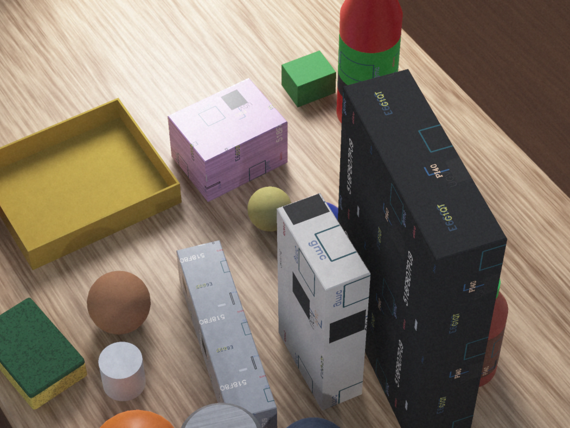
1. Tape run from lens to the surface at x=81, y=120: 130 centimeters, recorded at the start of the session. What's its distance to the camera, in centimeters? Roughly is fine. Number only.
130
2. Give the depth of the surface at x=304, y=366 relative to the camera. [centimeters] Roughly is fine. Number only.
113
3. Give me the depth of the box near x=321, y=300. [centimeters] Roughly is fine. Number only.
102
